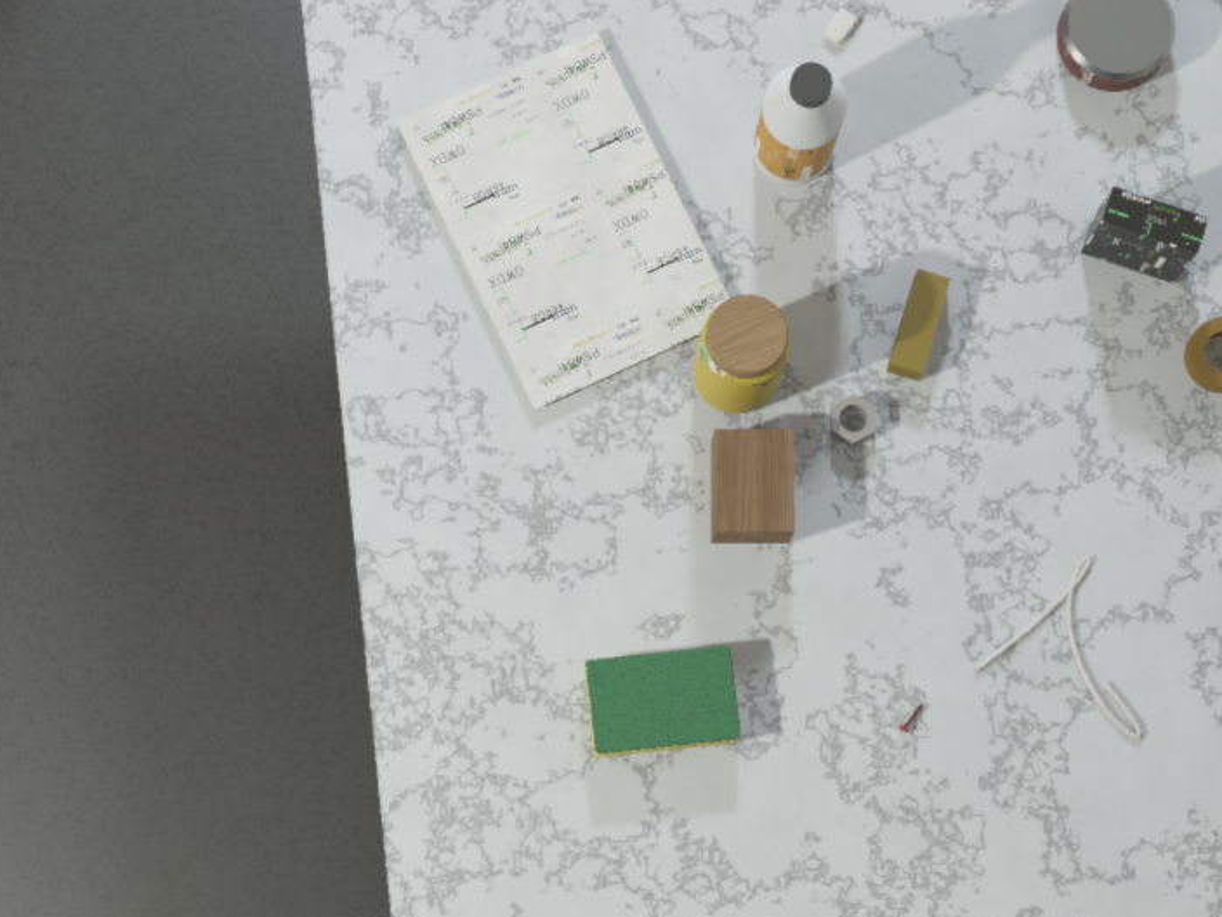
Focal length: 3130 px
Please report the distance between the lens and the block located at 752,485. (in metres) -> Around 2.26 meters.
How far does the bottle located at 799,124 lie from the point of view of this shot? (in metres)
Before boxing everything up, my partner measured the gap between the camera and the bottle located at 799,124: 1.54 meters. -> That's given as 1.54 meters.
